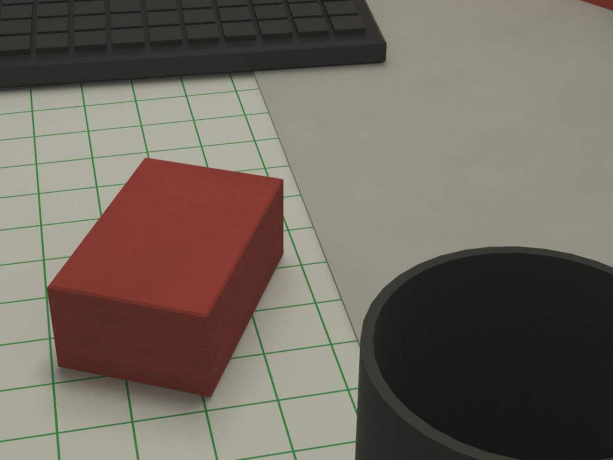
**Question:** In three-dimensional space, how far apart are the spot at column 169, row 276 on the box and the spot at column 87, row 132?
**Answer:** 175 millimetres

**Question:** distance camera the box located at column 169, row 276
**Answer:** 411 millimetres

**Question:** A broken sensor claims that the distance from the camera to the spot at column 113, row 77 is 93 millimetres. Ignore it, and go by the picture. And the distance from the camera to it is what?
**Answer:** 601 millimetres

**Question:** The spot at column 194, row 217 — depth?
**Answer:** 440 millimetres

